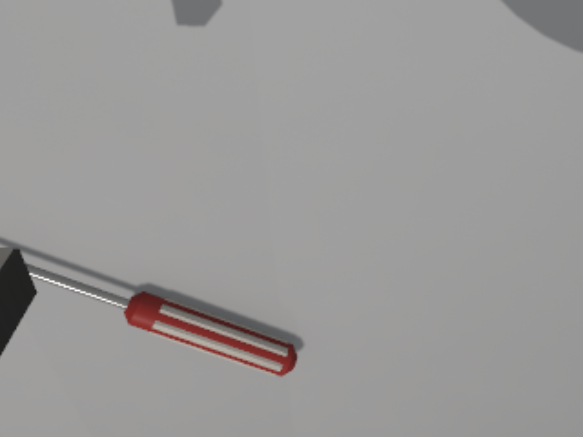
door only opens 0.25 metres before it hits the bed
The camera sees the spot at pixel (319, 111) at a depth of 0.18 metres.
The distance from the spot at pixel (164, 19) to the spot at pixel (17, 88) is 0.05 metres.
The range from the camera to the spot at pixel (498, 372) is 0.26 metres.
